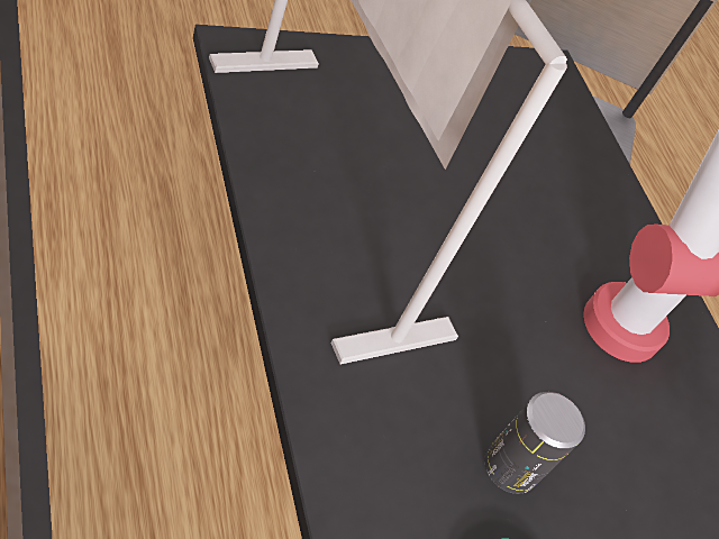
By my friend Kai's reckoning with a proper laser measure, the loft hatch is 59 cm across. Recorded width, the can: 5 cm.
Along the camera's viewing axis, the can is 76 cm out.
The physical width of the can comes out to 5 cm.
